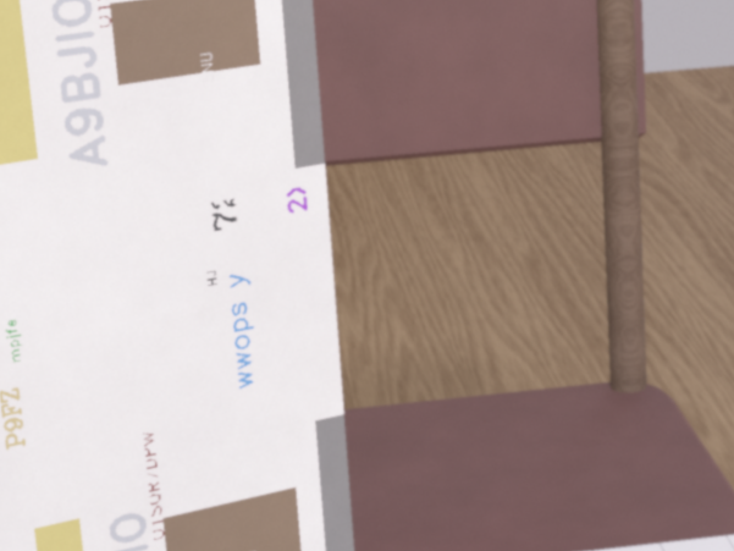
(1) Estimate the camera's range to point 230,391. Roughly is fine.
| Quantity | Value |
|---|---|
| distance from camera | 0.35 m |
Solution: 0.35 m
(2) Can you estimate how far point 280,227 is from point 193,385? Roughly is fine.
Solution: 0.03 m
